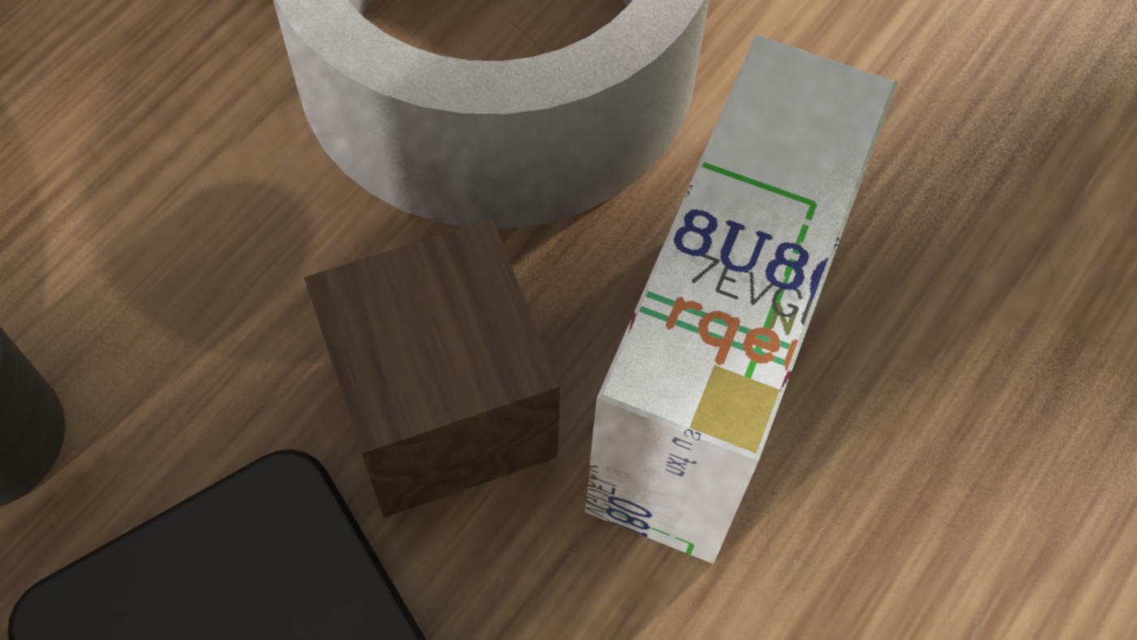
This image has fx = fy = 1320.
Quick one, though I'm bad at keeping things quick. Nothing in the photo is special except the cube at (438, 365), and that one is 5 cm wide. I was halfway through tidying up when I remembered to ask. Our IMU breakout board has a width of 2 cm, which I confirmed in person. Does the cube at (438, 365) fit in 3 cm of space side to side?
Nope

